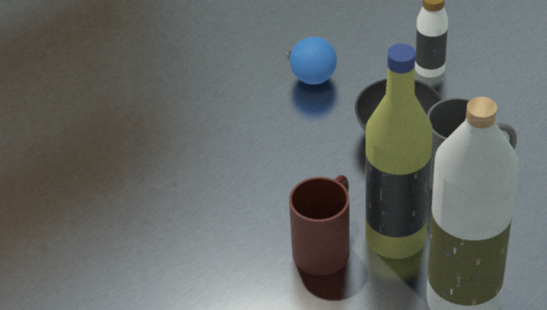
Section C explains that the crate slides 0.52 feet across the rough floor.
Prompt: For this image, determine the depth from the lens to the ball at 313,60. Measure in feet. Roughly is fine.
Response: 6 feet

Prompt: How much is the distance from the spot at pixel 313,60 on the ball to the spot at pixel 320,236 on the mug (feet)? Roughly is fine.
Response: 1 foot

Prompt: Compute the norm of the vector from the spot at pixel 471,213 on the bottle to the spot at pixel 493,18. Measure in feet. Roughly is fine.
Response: 2 feet

